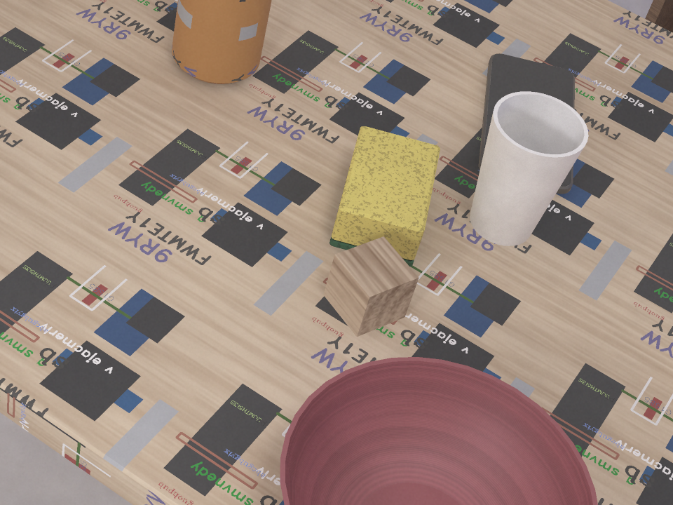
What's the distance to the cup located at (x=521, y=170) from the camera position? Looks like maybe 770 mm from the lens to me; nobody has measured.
About 927 mm

